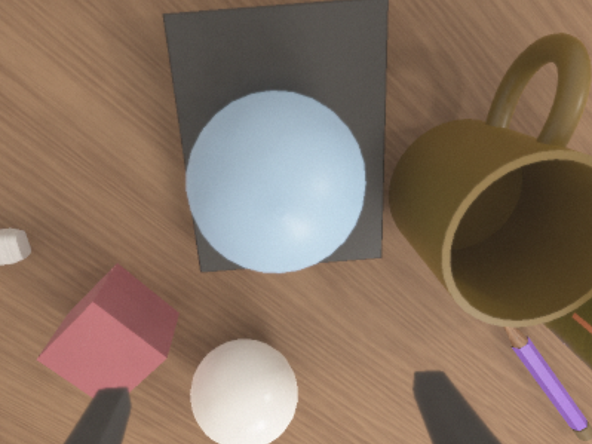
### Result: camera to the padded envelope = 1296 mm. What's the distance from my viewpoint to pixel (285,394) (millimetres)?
About 234 mm

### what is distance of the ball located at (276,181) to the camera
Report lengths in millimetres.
About 154 mm

